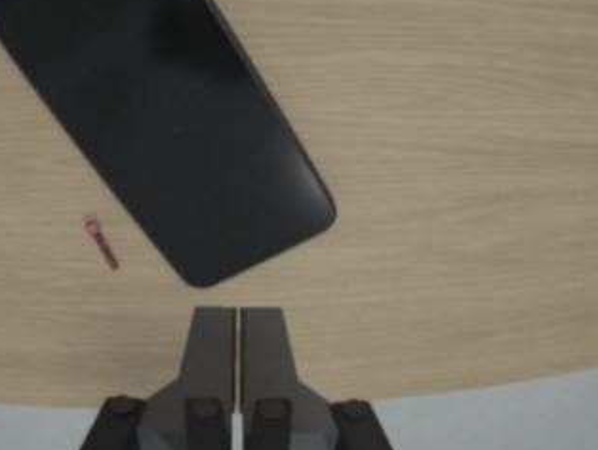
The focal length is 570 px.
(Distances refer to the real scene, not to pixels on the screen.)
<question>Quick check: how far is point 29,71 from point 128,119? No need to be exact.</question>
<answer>Straight line: 4 cm.</answer>
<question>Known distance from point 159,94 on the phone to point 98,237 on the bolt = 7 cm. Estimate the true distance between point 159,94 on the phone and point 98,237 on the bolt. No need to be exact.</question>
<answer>Straight line: 7 cm.</answer>
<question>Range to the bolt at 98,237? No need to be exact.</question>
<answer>23 cm from the camera.</answer>
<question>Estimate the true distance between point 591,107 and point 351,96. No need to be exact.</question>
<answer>It comes to 11 cm.</answer>
